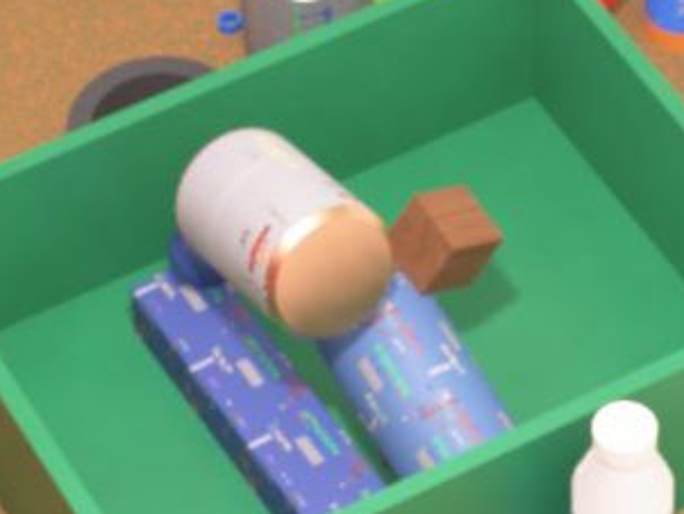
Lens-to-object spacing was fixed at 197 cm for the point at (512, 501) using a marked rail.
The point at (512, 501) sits 197 cm from the camera.
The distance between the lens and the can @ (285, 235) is 196 cm.
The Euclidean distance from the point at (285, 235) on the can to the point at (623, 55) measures 25 cm.
